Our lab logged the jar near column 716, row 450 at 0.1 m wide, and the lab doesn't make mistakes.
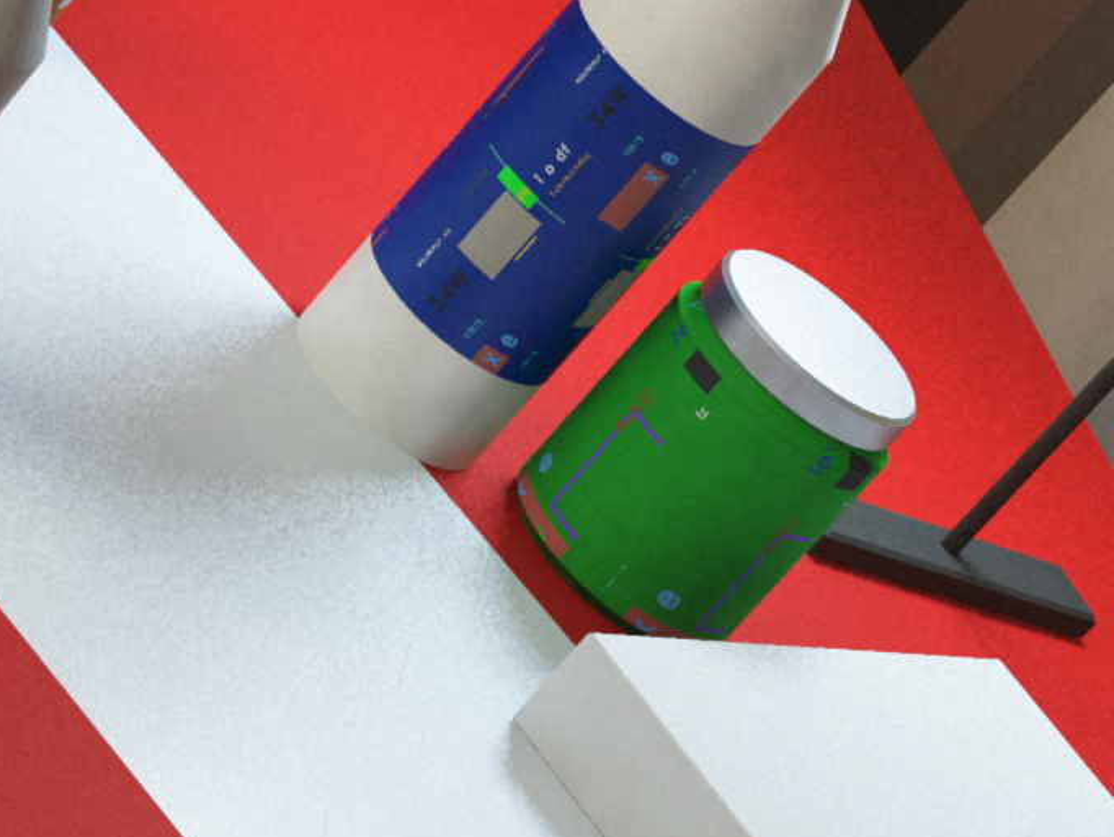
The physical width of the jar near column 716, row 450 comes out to 0.1 m.
